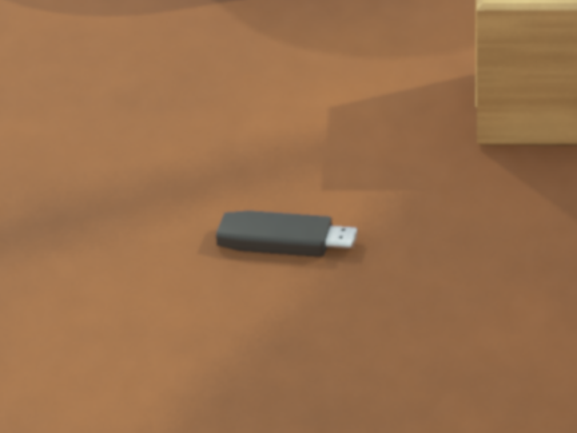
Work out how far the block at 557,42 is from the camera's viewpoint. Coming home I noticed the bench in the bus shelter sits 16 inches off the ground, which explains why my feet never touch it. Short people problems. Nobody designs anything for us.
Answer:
26.5 inches
